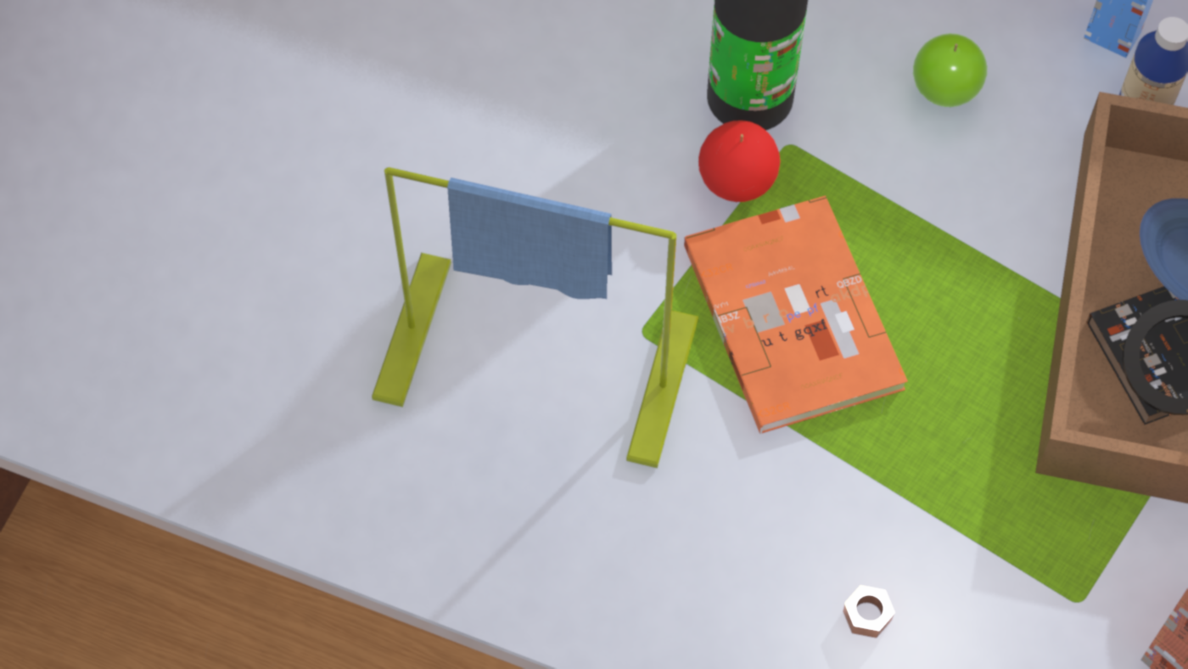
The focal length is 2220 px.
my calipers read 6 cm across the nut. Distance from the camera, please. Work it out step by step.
True span = 6.0 cm, as given
Edge pixels: (844, 607), (892, 616)
Apparent span = √((892 − 844)² + (616 − 607)²) = 49 px
Depth = focal length × true span ÷ apparent span = 2220 × 6.0 ÷ 49 = 271.8 cm
